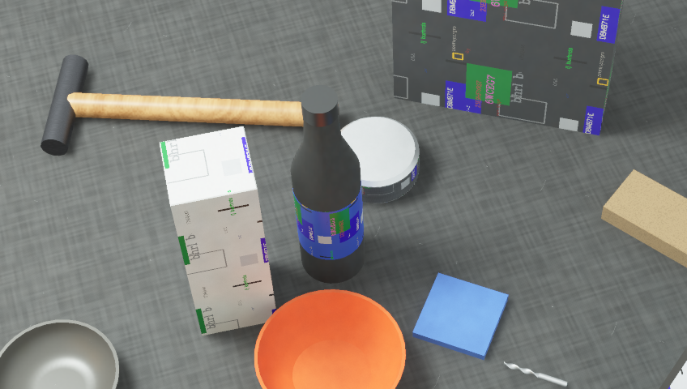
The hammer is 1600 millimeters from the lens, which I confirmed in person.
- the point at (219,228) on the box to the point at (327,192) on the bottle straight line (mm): 113
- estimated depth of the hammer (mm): 1600
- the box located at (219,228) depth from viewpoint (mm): 1313
